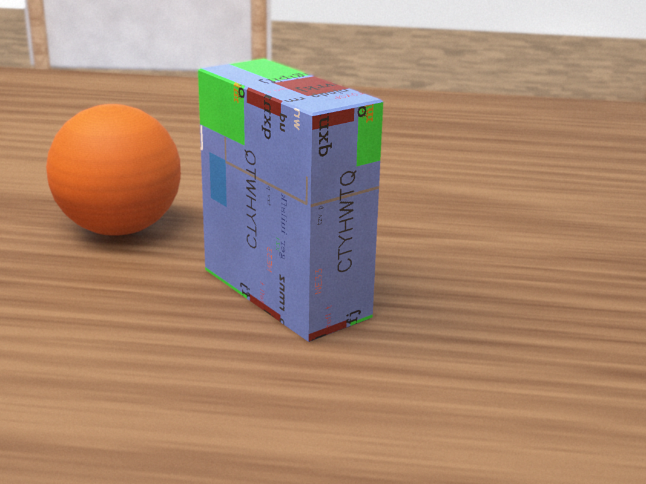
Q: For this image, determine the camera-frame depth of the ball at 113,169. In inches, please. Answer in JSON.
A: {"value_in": 14.4}
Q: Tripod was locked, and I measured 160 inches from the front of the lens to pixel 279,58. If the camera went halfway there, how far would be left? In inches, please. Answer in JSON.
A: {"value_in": 80}
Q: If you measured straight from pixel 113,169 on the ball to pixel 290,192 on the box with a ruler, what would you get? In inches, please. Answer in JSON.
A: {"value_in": 4}
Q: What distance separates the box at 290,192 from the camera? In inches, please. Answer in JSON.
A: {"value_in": 12.5}
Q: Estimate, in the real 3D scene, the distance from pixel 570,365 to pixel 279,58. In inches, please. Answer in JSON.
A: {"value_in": 151.7}
